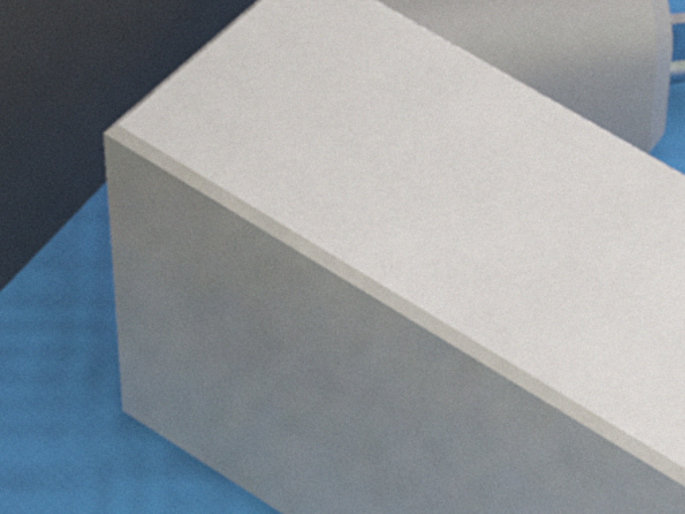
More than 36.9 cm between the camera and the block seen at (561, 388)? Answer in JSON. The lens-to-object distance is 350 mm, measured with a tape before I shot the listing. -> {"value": false}
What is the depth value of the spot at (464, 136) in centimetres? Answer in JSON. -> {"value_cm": 37.1}
